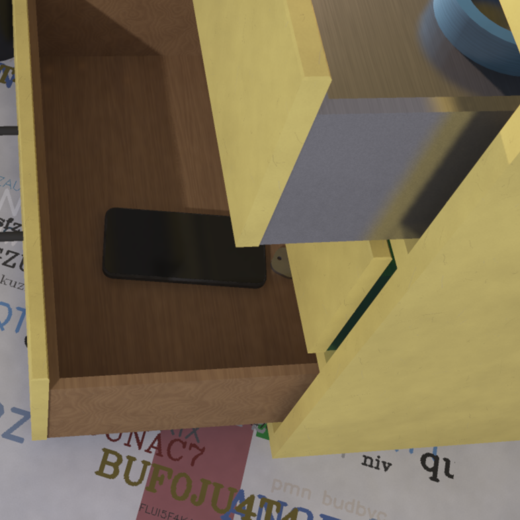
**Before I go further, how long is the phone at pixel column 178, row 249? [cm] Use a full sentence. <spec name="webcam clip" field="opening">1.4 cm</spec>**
Along its longest axis, the phone at pixel column 178, row 249 measures 14.6 cm.

